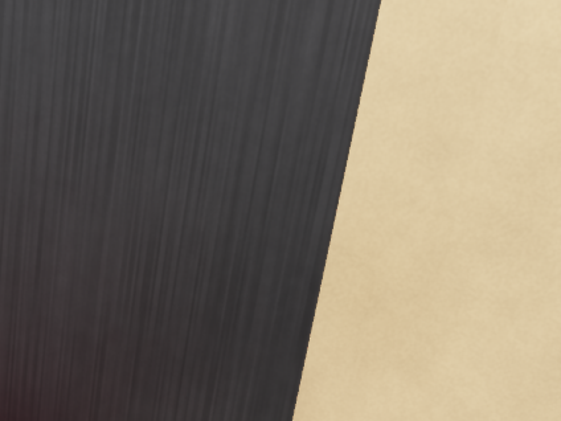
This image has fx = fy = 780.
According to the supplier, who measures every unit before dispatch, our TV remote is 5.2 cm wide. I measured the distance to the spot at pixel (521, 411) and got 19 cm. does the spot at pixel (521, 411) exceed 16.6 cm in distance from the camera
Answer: Yep.
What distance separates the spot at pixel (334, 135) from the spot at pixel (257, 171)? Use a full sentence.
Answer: The 3D distance between the spot at pixel (334, 135) and the spot at pixel (257, 171) comes to 1.9 cm.
